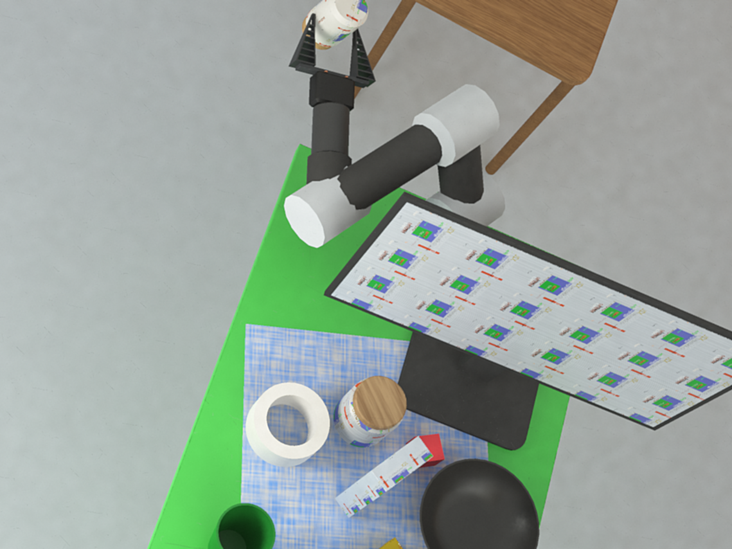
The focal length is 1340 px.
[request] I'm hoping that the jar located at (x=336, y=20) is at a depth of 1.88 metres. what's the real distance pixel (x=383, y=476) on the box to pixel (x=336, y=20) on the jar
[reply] 0.65 metres
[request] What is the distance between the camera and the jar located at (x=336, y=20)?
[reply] 1.92 metres
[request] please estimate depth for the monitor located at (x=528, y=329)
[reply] 1.87 metres
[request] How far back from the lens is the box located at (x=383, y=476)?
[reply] 1.8 metres
